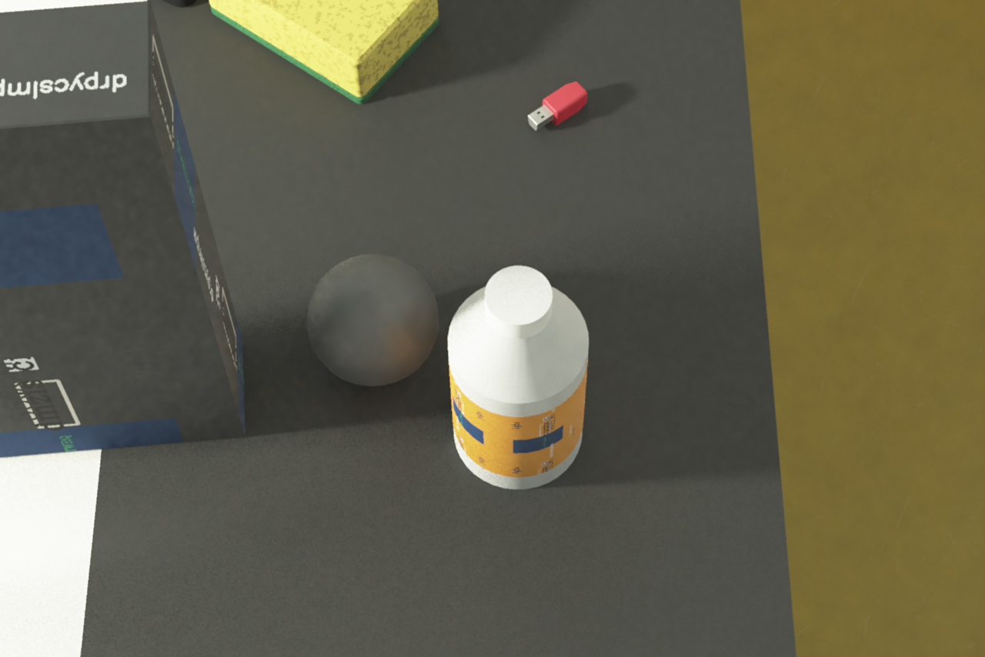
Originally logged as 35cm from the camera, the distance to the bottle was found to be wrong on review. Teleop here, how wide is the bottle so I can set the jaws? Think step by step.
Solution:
Depth: about 87.1 cm
Opposite edges: (450, 377), (585, 377)
Size in pixels = 585 - 450 = 135 px
Focal length: about 1890 px
Actual size = depth * size in pixels / focal length = 87.1 * 135 / 1890 = 6.2 cm
